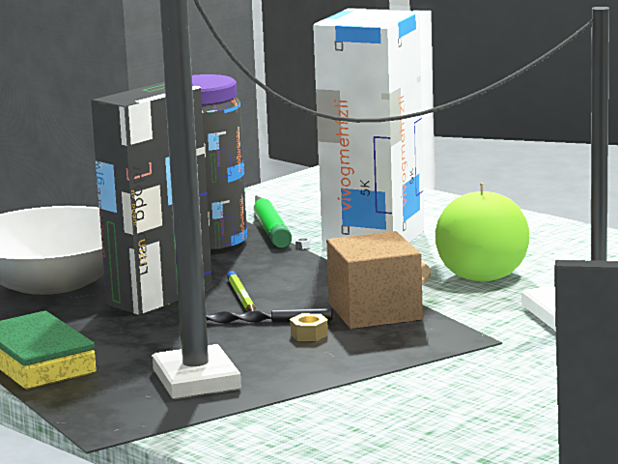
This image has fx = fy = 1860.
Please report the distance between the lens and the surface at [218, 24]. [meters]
3.1 metres

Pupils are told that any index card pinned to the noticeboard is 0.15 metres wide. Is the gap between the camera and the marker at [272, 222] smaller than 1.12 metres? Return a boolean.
False

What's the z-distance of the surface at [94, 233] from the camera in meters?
1.66 metres

